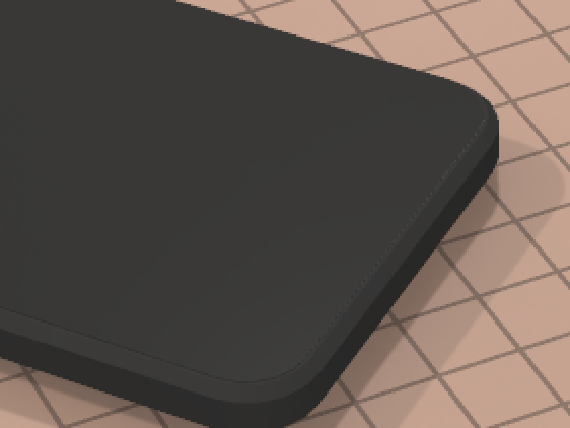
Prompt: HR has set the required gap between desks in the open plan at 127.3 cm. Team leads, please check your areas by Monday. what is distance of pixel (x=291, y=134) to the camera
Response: 55.2 cm

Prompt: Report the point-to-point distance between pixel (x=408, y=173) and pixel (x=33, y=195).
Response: 4.9 cm

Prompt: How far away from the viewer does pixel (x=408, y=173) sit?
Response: 54.5 cm

